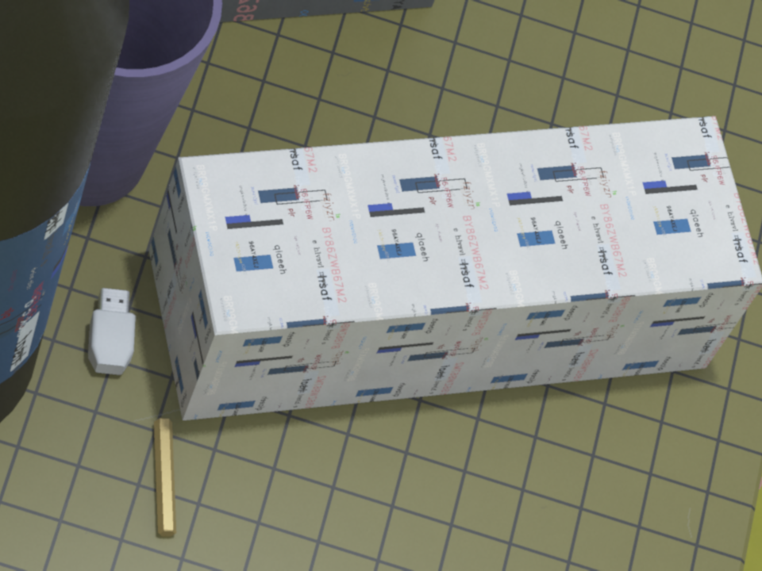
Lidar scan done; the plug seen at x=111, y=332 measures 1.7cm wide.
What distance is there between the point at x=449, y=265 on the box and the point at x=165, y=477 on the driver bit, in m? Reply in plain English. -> I get 0.134 m.
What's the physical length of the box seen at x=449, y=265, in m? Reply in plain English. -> 0.229 m end to end.
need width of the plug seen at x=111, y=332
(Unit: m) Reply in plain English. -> 0.017 m wide.
